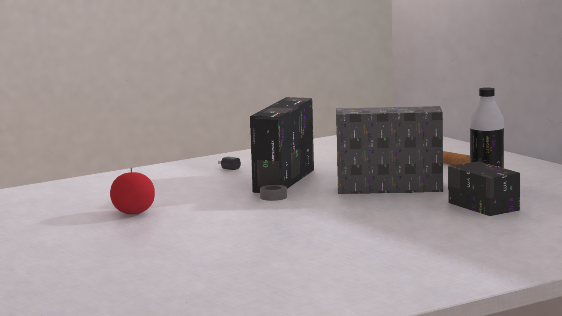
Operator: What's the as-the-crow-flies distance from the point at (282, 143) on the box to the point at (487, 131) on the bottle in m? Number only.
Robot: 0.4
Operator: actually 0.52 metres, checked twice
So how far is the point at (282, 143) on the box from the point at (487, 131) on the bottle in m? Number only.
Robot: 0.52
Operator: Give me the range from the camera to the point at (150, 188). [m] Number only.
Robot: 3.7
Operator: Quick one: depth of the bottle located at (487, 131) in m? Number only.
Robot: 3.85
